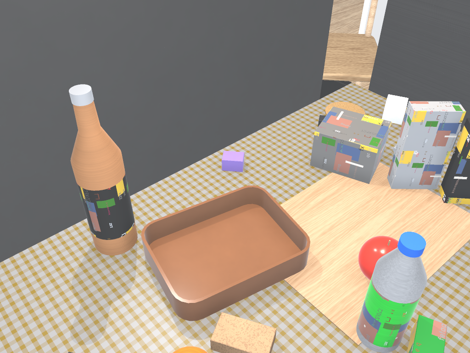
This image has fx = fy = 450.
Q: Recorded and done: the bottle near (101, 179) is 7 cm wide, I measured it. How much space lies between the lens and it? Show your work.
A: Actual size ~ 7.0 cm (given)
Opposite edges: (75, 176), (123, 162)
Apparent size = sqrt((123 - 75)**2 + (176 - 162)**2) = 50 px
Distance from the camera = focal length * actual size / apparent size = 450 * 7.0 / 50 = 63.0 cm
